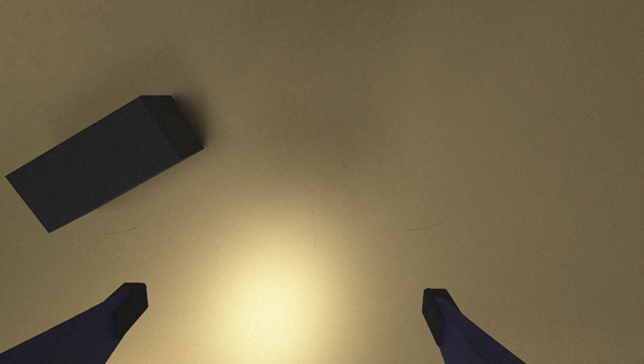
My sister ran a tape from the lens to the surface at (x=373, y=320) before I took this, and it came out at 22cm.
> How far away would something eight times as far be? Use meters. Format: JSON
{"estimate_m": 1.76}
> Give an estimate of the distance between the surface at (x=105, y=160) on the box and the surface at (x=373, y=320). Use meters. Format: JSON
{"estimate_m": 0.172}
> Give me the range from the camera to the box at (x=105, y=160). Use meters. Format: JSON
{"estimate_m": 0.163}
